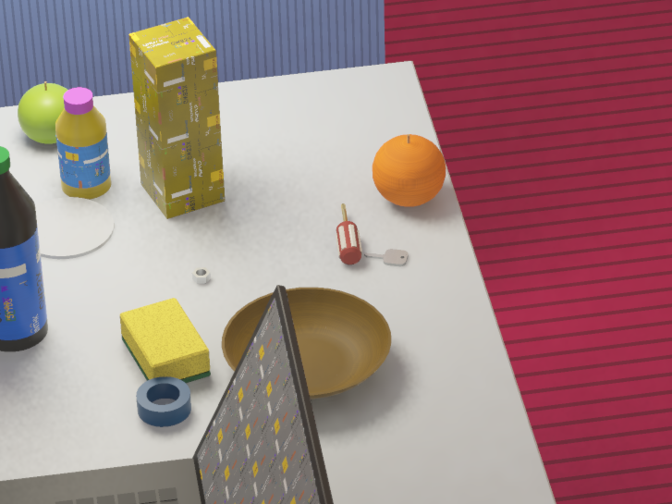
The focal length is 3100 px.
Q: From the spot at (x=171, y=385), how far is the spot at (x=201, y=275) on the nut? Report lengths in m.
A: 0.19 meters
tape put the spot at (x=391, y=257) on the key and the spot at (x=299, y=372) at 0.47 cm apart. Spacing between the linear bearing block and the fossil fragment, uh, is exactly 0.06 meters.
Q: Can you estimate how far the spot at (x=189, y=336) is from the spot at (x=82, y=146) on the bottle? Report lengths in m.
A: 0.29 meters
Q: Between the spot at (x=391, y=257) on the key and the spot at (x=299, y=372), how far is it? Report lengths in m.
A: I think there's been a mix-up: it looks like 0.47 meters, not 0.47 cm.
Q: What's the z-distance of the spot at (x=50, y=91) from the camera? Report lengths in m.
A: 3.28 meters
